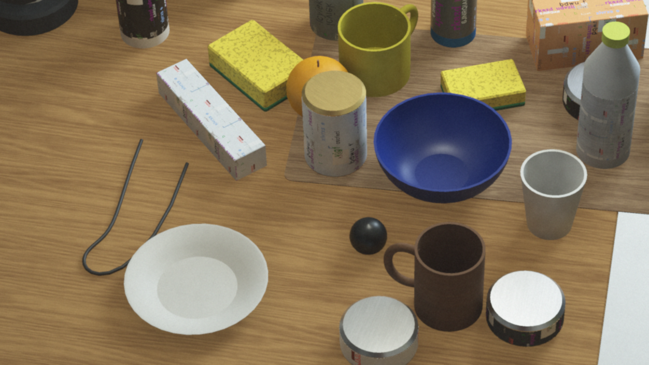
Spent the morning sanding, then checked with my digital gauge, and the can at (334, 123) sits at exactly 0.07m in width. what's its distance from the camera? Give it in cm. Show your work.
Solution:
True size ≈ 7.0 cm (from the question)
Endpoints: (303, 124), (366, 123)
Size in the image = sqrt((366 - 303)^2 + (124 - 123)^2) = 63 px
Focal length ≈ 1920 px
Distance from the camera = focal length * true size / size in the image = 1920 * 7.0 / 63 = 213.3 cm
